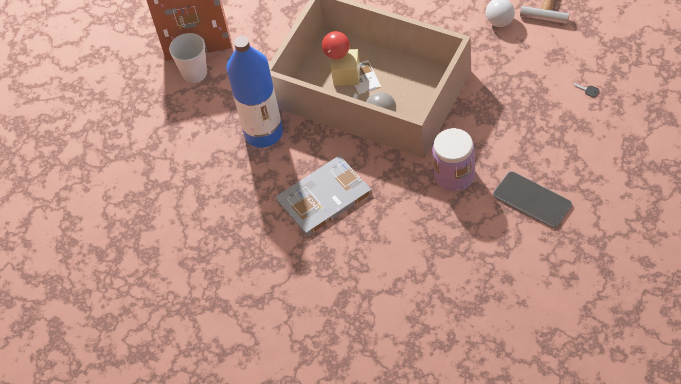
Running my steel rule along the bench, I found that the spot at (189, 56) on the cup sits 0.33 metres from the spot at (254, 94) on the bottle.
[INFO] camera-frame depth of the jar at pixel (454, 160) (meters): 2.57
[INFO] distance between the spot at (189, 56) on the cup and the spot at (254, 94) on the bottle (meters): 0.33
